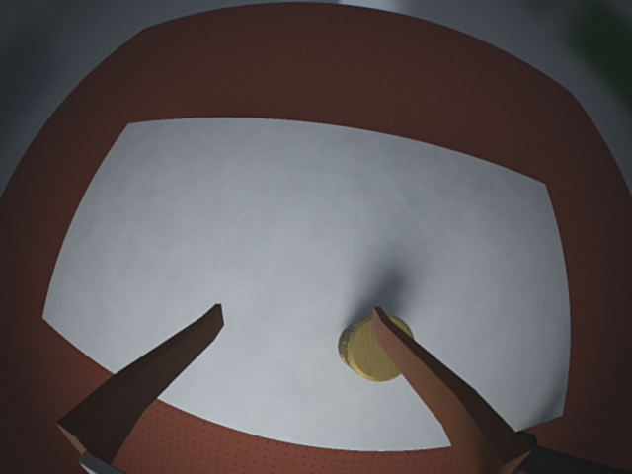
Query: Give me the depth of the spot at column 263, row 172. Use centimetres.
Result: 44.6 centimeters
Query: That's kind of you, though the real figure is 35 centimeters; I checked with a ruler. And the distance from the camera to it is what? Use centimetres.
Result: 35 centimeters
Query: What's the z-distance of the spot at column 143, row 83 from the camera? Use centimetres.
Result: 135.3 centimeters
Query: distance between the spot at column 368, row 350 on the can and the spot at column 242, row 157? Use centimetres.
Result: 32.4 centimeters
